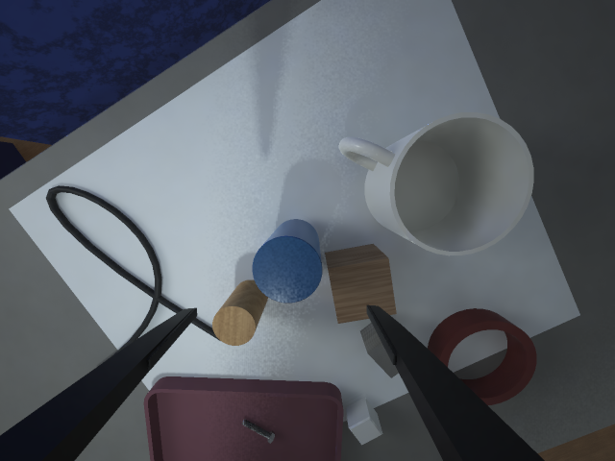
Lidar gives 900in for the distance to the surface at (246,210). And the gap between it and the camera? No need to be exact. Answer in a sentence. I think there's been a mix-up: it looks like 9in, not 900in.
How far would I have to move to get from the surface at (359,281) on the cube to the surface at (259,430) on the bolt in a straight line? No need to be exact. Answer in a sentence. My estimate is 9in.
